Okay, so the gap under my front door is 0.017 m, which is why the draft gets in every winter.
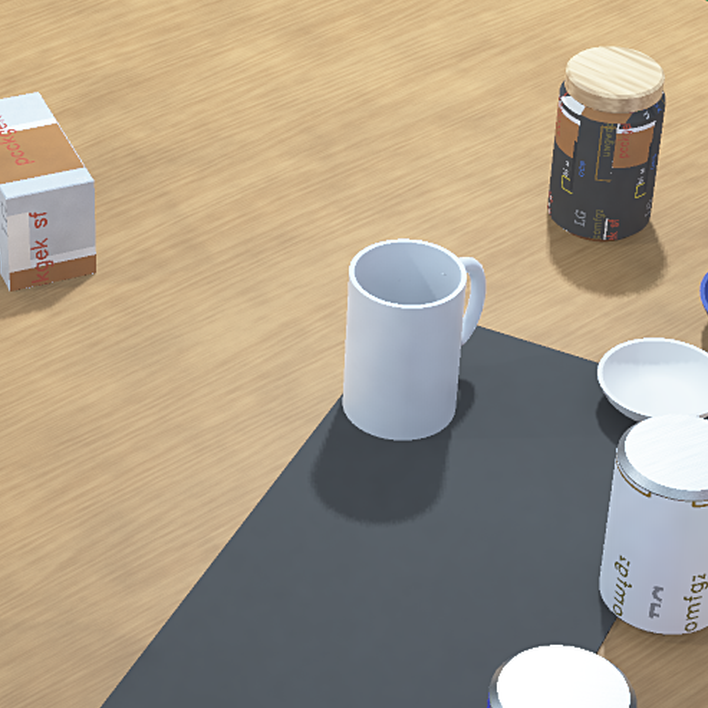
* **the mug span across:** 0.07 m
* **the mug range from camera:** 1.56 m
